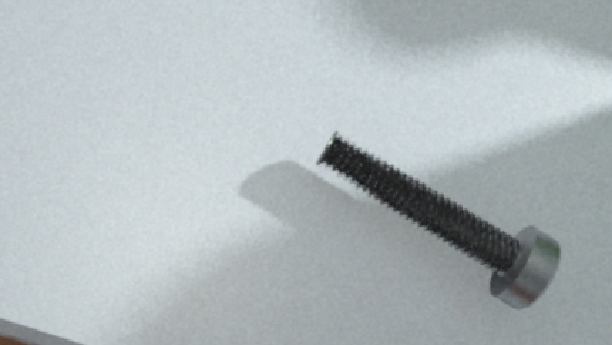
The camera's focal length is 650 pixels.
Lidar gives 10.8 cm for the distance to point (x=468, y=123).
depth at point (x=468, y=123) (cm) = 10.8
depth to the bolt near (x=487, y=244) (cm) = 9.2
